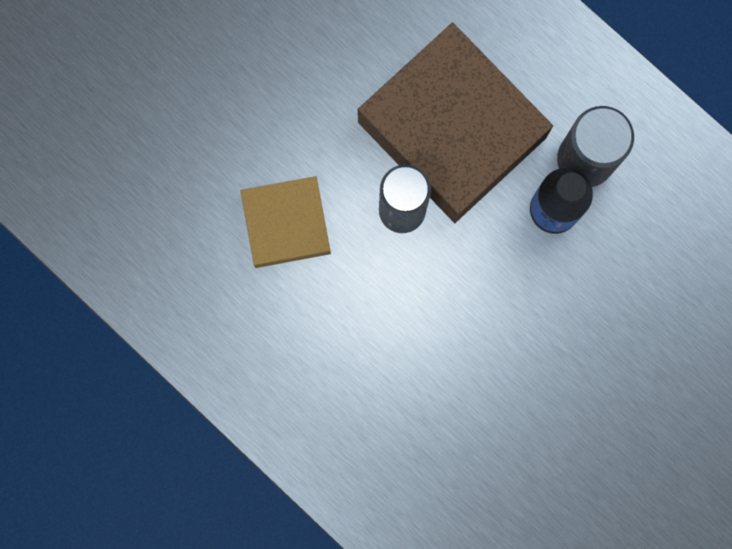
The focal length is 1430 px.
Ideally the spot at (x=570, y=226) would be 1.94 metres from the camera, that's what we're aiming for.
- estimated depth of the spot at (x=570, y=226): 1.57 metres
